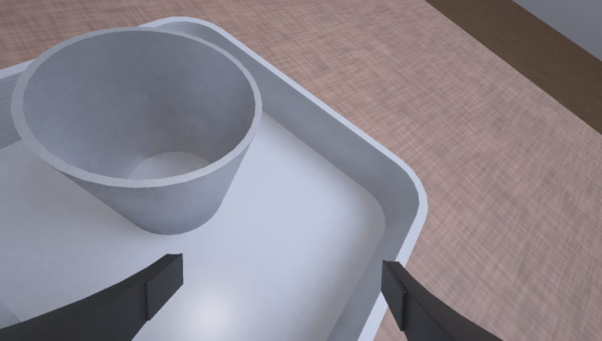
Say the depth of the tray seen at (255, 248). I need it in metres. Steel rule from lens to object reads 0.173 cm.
It looks closer to 0.173 meters, so I'd double-check that 0.173 cm.
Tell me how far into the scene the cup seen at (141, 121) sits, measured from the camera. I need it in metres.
0.16 meters
